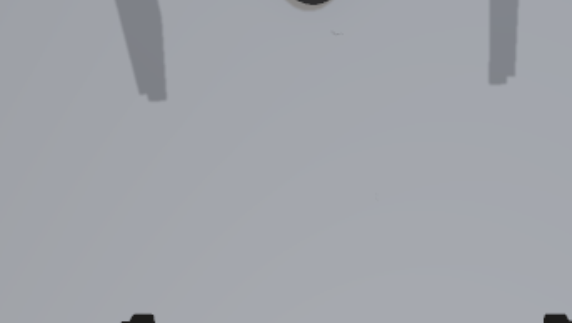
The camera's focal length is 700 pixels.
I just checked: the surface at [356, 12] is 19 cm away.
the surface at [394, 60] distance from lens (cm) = 19.3
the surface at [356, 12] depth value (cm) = 19
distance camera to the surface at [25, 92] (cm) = 20.1
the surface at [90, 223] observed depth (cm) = 21
